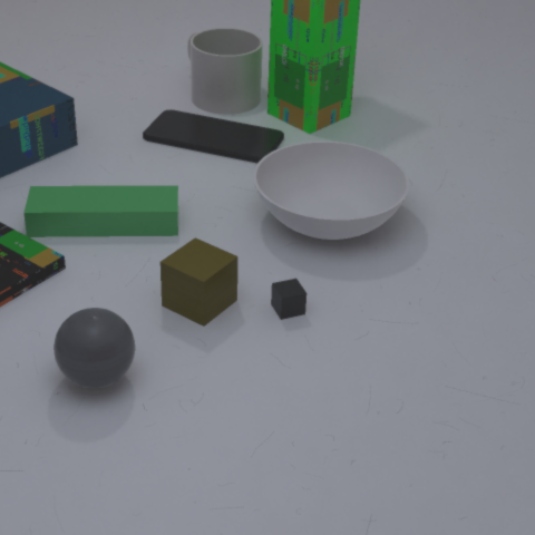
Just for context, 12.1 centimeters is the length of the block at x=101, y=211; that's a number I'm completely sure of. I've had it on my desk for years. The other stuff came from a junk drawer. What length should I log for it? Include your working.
Physical span = 12.1 cm (as stated)
Answer: 12.1 cm
